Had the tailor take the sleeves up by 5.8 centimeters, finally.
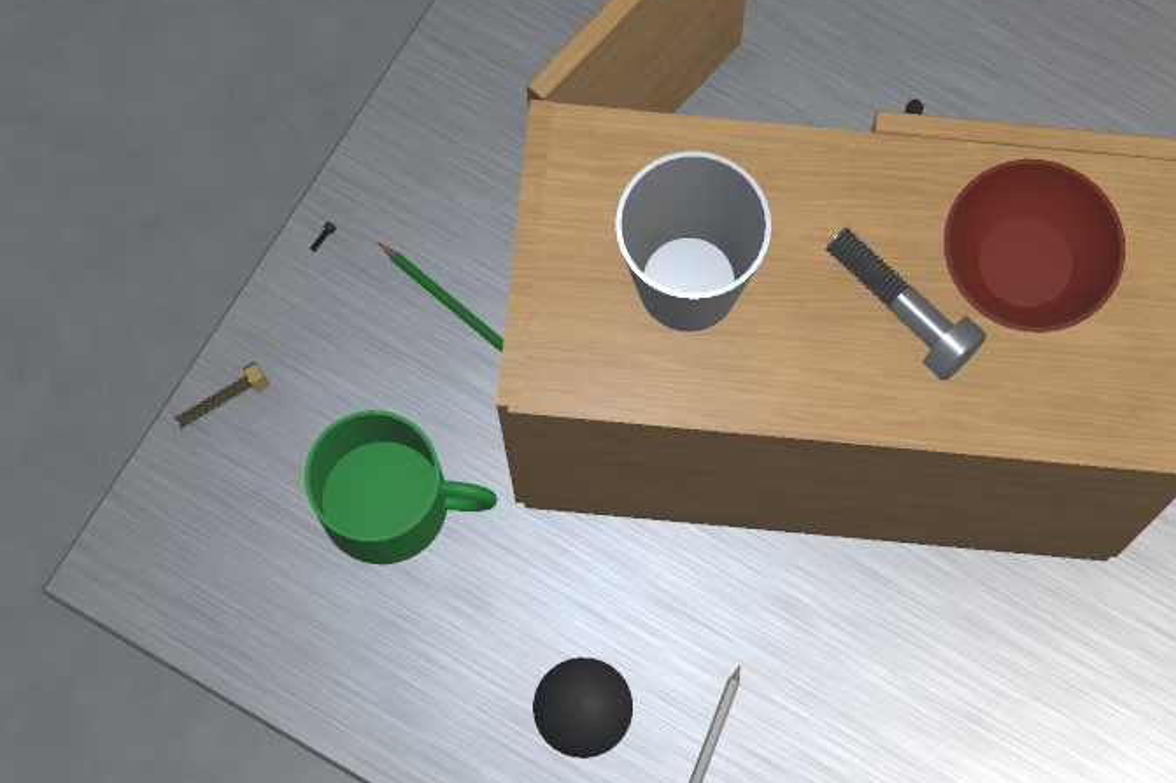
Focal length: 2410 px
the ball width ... 6 centimeters
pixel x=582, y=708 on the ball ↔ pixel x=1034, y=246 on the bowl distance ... 42 centimeters
